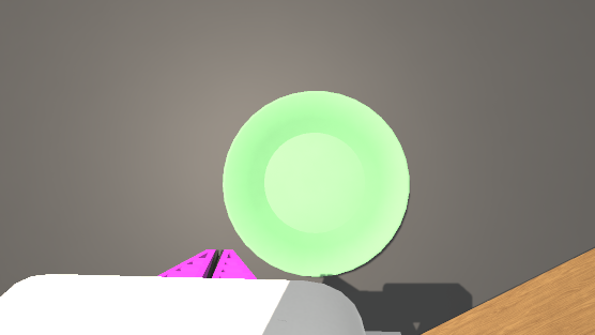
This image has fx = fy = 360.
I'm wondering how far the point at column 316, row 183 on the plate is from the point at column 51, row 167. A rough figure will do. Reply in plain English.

Close to 32 cm.

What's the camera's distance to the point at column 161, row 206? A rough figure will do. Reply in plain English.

The point at column 161, row 206 sits about 40 cm away.

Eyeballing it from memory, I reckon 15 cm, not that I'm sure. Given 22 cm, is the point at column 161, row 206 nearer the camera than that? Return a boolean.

False

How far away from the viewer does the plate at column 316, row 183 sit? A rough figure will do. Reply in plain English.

39 cm or so.

